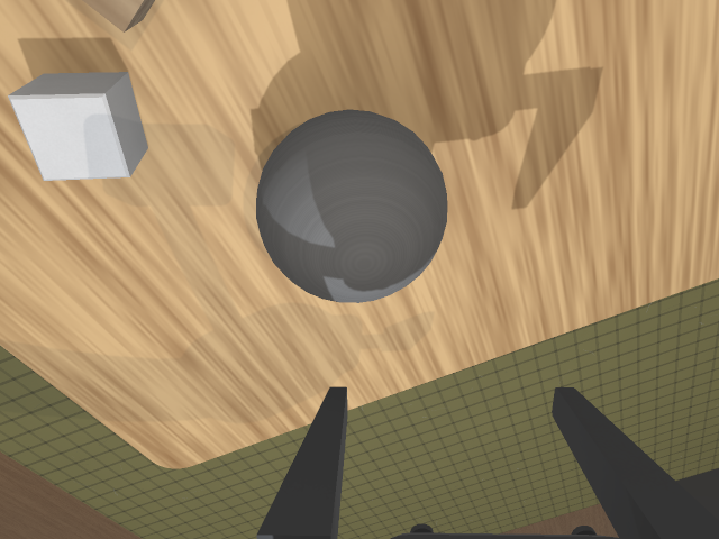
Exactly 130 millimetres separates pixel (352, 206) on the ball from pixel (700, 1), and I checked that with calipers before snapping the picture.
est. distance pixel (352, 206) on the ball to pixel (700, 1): 130 millimetres
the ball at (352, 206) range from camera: 112 millimetres
